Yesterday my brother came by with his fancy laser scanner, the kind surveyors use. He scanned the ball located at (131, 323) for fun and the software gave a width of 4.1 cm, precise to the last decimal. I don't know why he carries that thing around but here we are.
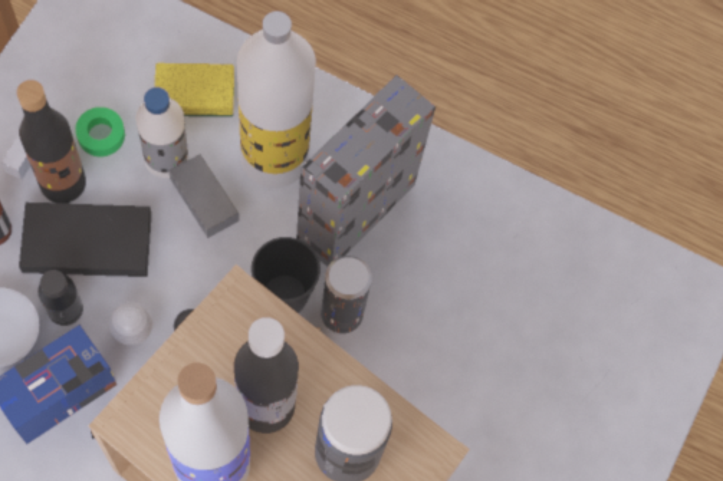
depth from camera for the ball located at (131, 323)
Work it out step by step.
True size = 4.1 cm (as stated)
Opposite edges: (109, 324), (151, 324)
Size in the image = 151 - 109 = 42 px
Focal length: about 1240 px
Distance = focal length * true size / size in the image = 1240 * 4.1 / 42 = 121.0 cm
